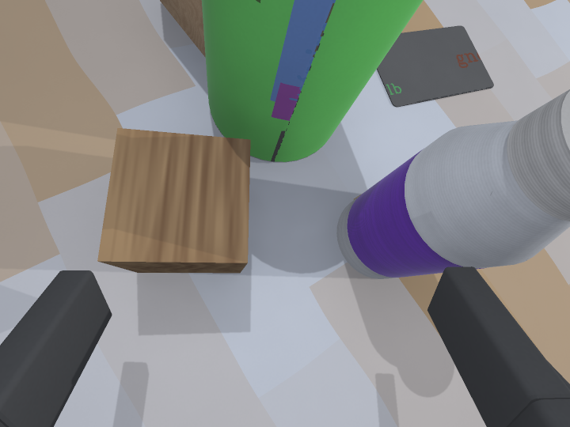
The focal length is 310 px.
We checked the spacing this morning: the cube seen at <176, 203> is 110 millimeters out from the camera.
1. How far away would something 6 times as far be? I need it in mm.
It works out to 660 millimeters.
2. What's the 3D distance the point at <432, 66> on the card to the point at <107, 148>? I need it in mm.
It comes to 218 millimeters.
